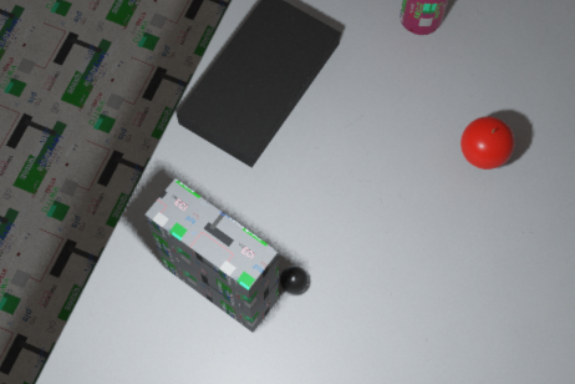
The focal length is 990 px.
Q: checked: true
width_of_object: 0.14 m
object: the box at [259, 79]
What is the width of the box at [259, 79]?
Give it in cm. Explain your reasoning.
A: Real span = 14.0 cm (from the question)
Answer: 14.0 cm
